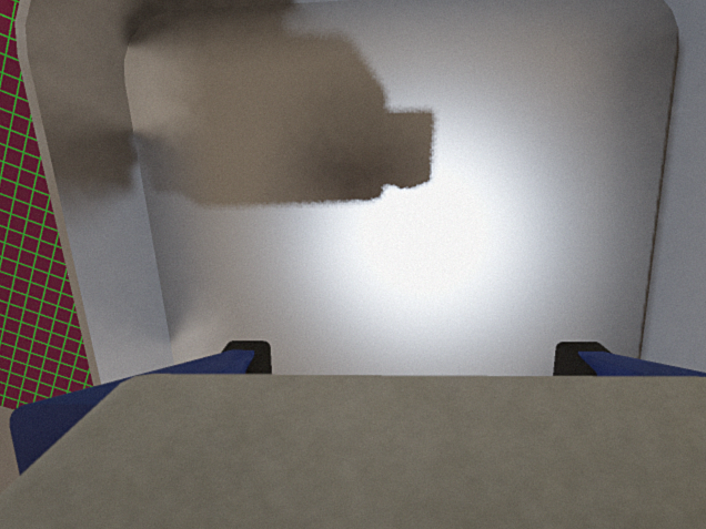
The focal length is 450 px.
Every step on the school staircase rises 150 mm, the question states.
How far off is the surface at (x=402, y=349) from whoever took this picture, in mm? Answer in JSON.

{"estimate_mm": 254}

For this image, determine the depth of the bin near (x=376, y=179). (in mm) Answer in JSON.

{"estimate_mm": 229}

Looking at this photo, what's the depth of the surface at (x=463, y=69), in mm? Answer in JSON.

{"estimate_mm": 216}

